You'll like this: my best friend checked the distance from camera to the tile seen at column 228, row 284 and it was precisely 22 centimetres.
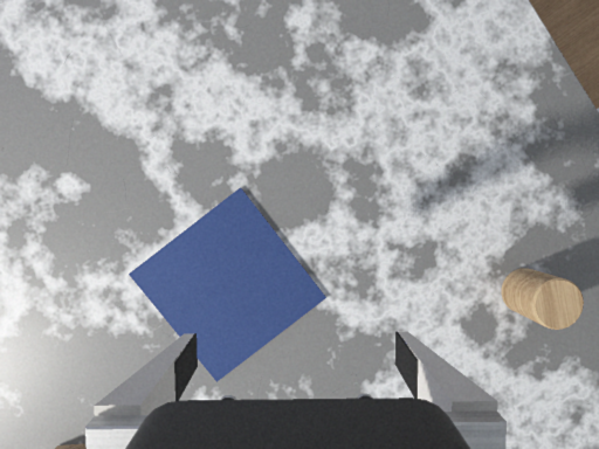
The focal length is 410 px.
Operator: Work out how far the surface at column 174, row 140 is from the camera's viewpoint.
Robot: About 21.6 centimetres
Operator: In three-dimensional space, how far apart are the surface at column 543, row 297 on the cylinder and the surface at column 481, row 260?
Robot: About 3.7 centimetres
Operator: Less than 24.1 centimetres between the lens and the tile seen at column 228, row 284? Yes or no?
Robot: Yes
